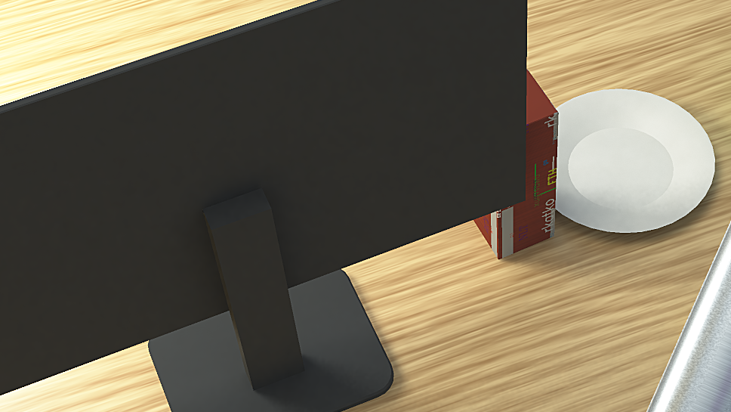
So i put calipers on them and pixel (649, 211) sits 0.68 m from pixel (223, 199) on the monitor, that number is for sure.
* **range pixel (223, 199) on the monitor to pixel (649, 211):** 0.68 m
